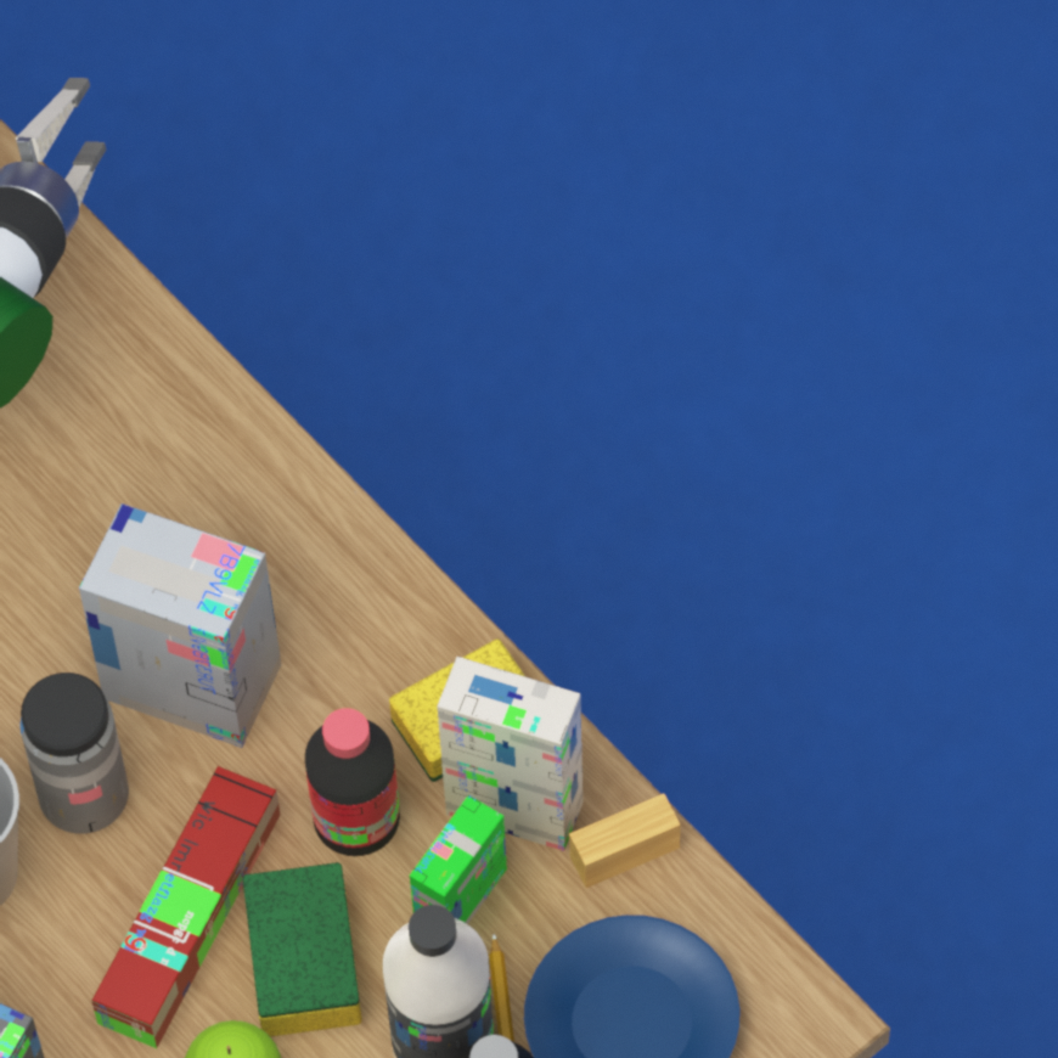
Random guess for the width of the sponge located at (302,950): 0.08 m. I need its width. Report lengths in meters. Somewhere near 0.07 m.
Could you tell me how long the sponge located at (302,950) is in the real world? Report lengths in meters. Somewhere around 0.11 m.
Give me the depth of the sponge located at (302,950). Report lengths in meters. Somewhere near 3.2 m.
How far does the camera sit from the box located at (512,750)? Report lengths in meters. Estimated at 3.17 m.
